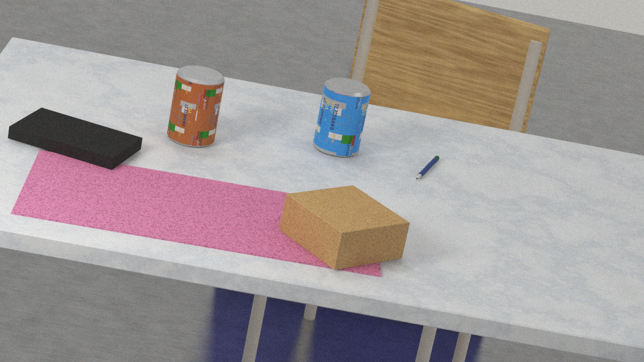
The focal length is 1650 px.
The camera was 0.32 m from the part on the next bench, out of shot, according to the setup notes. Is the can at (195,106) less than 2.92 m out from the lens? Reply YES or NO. YES
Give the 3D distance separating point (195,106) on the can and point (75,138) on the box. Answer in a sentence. In the real scene, point (195,106) on the can and point (75,138) on the box are separated by 0.19 m, point to point.
